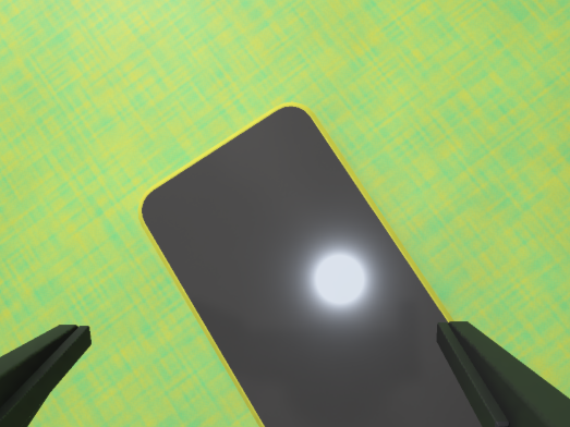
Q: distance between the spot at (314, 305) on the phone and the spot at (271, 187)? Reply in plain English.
Looks like 4 cm.

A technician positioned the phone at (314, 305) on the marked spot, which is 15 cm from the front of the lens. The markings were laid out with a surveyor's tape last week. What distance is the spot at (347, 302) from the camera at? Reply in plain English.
Depth: 14.9 cm.

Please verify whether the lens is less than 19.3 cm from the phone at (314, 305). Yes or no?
Yes.

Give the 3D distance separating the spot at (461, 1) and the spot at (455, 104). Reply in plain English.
It comes to 3.7 cm.

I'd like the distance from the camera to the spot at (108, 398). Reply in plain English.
16.3 cm.

